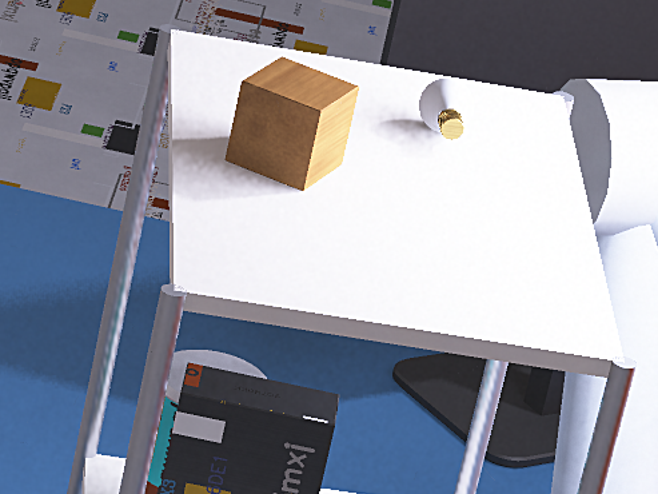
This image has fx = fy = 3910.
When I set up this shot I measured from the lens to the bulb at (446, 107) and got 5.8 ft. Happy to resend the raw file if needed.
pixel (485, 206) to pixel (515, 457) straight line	2.6 ft
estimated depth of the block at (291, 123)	5.5 ft
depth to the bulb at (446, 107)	5.8 ft
